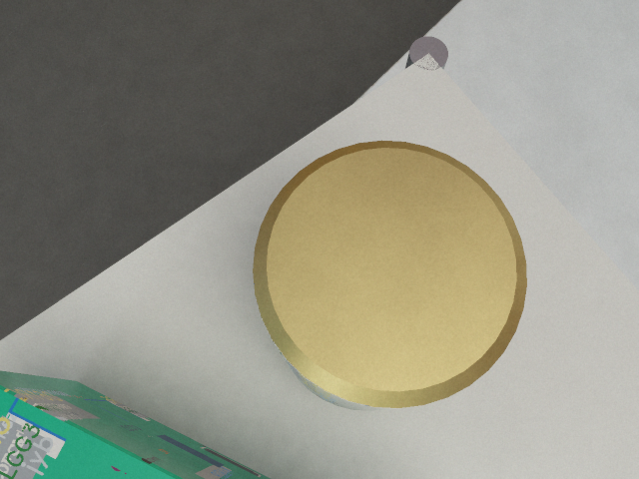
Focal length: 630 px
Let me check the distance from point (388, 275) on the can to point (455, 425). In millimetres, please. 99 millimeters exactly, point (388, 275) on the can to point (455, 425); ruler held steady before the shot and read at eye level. 99 millimeters
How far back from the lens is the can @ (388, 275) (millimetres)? 132 millimeters
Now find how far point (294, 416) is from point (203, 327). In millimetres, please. 44 millimeters
